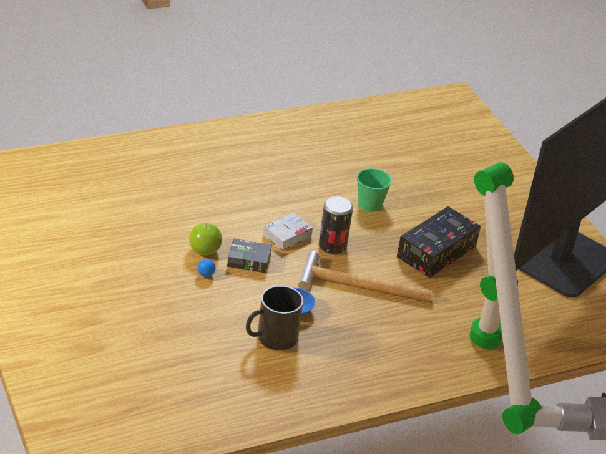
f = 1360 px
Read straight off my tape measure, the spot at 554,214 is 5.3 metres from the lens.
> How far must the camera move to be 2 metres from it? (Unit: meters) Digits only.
3.3
